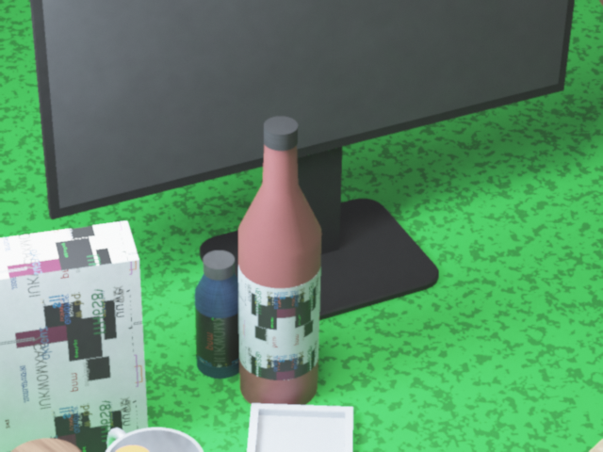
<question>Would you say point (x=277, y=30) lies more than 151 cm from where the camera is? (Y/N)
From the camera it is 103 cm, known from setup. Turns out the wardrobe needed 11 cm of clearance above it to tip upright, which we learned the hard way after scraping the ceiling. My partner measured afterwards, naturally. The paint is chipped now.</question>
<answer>N</answer>
